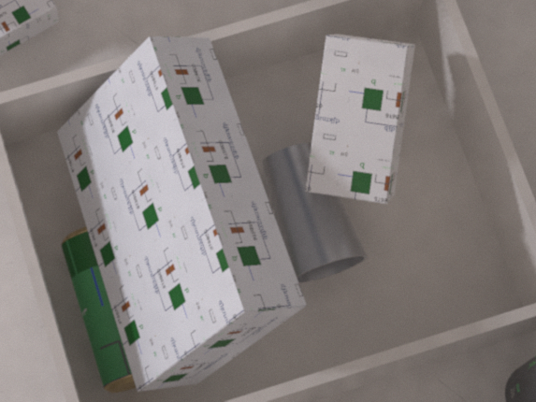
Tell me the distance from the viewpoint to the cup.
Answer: ~1.36 m
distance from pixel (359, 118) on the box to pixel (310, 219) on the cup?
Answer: ~0.11 m
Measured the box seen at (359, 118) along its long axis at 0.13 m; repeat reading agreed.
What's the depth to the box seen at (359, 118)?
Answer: ~1.33 m
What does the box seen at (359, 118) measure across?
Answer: ~0.07 m
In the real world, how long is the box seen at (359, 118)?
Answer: 0.13 m
